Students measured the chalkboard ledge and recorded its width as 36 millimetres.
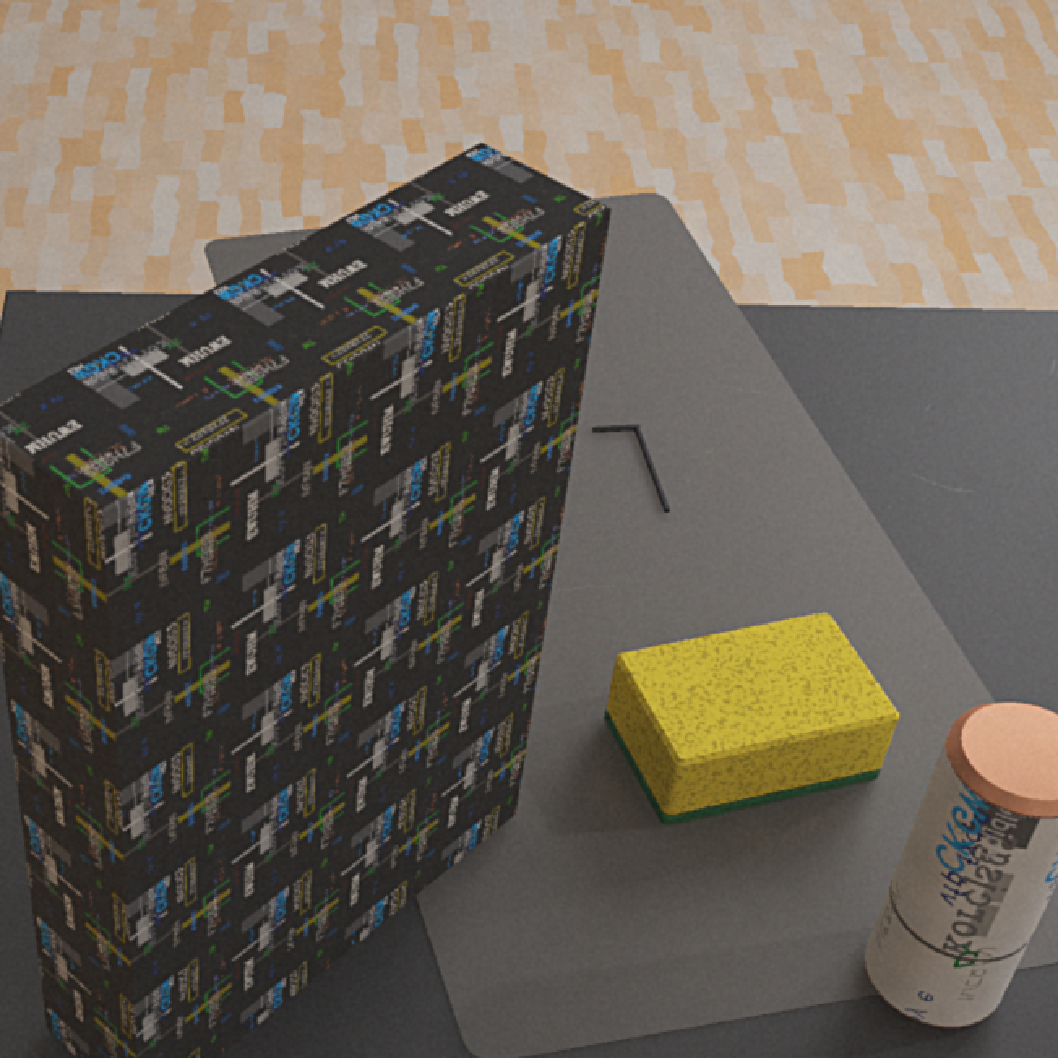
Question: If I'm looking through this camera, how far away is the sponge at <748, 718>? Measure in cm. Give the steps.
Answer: Physical size ≈ 7.5 cm
Edges: (732, 632), (770, 801)
Size in pixels = sqrt((770 - 732)^2 + (801 - 632)^2) = 173 px
Focal length ≈ 1940 px
Distance from the camera = focal length * physical size / size in pixels = 1940 * 7.5 / 173 = 84.1 cm
